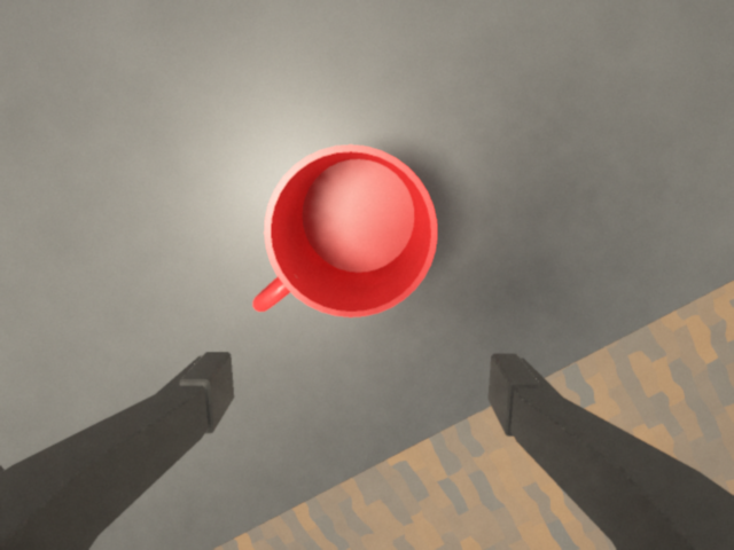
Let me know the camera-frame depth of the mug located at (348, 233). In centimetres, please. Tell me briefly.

About 32.3 cm.

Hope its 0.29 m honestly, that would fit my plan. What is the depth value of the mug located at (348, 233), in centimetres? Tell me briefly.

Roughly 32.3 cm from the viewpoint.

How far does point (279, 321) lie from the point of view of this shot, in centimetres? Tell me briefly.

It's 34.4 cm away.

